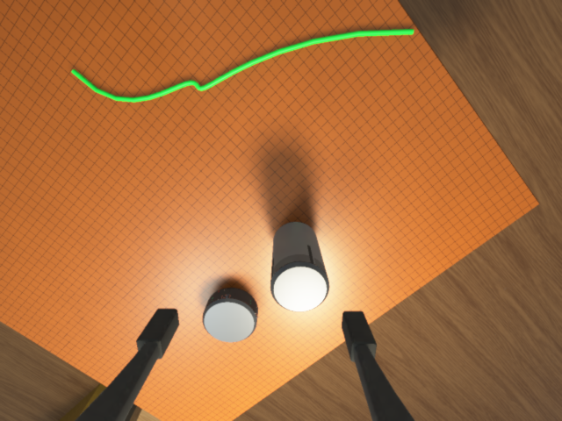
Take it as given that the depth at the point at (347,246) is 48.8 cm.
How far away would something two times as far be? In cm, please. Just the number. 97.6
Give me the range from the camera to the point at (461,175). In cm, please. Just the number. 44.5
